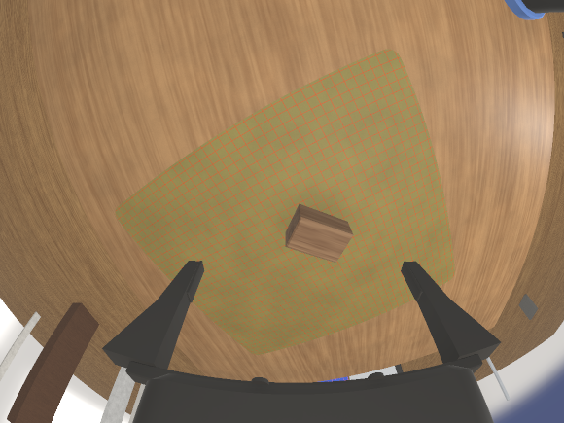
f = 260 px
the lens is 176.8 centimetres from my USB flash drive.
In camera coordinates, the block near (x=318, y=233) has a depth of 24.7 centimetres.
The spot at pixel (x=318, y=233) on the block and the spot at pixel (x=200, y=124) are 15.5 centimetres apart.
